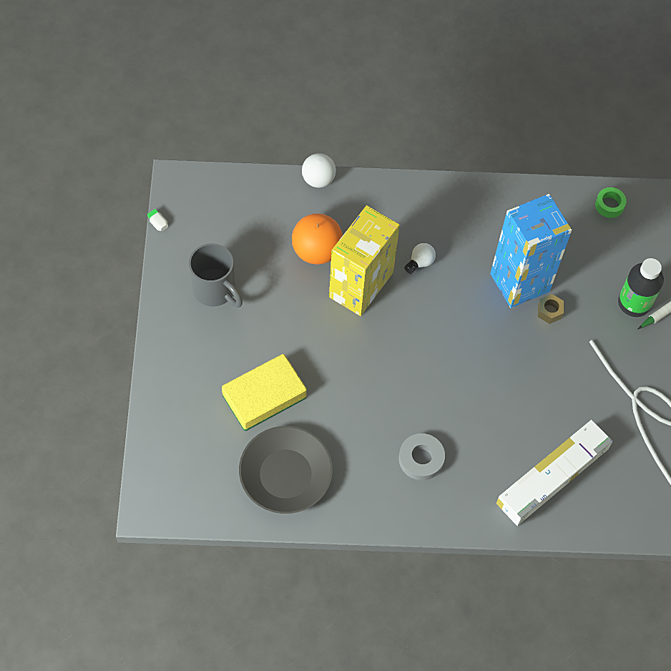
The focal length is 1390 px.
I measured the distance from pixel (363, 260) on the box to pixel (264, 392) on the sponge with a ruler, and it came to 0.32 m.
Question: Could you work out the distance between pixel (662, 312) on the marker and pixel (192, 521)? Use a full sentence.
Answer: Measured in 3D, the distance from pixel (662, 312) on the marker to pixel (192, 521) is 1.03 m.

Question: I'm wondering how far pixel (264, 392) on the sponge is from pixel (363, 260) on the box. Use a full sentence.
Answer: The distance from pixel (363, 260) on the box to pixel (264, 392) on the sponge is 0.32 m.

